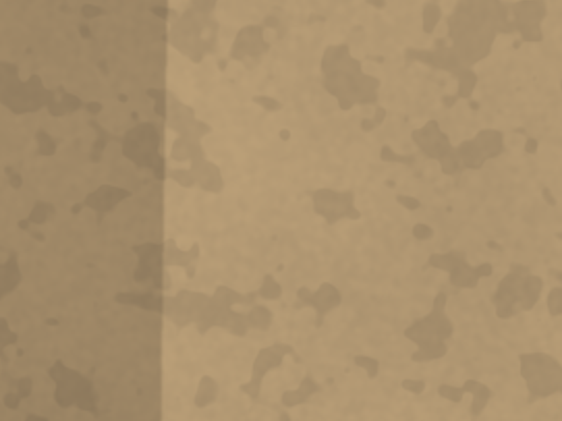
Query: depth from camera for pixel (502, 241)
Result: The depth is 3.3 inches.
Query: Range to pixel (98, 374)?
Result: Approximately 3.4 inches.
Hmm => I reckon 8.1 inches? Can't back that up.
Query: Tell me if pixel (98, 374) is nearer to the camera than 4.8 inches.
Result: yes
